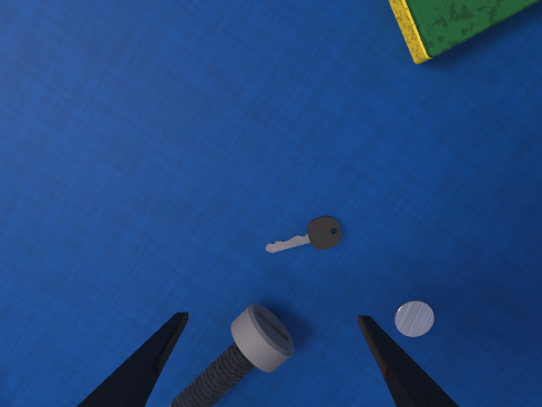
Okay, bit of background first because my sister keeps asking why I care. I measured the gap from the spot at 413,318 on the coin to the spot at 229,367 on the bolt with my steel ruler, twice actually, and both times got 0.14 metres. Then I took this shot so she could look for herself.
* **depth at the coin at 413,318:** 0.279 metres
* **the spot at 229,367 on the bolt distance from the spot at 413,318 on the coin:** 0.14 metres
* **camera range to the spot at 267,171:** 0.263 metres
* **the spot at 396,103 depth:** 0.254 metres
